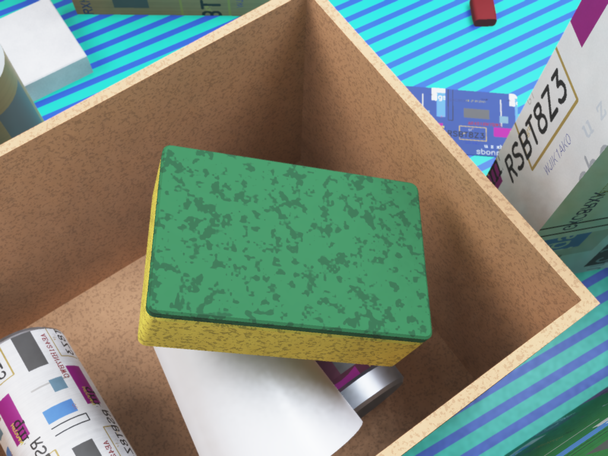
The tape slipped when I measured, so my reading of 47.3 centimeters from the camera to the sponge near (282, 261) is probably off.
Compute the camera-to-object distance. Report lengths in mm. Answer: 286
